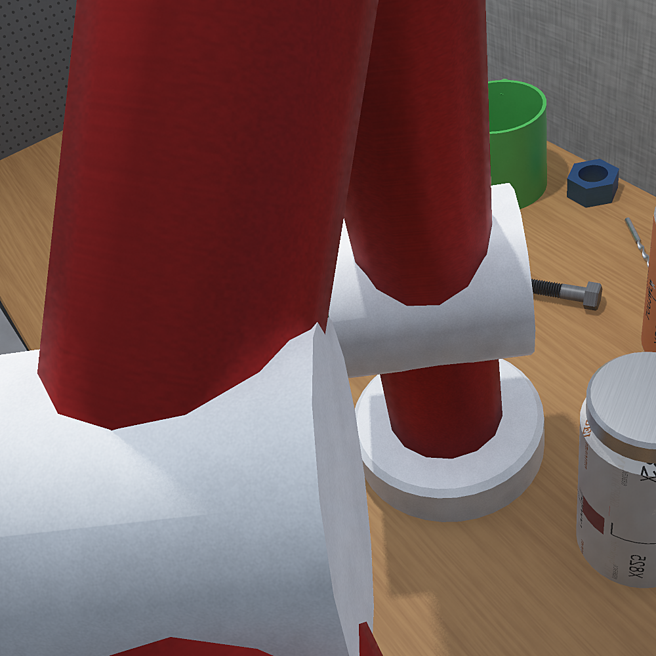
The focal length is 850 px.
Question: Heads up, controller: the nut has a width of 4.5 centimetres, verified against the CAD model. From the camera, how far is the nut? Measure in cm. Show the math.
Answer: Real size ≈ 4.5 cm (given)
Opposite edges: (567, 183), (617, 183)
Size in pixels = 617 - 567 = 50 px
Depth = focal length * real size / size in pixels = 850 * 4.5 / 50 = 76.5 cm
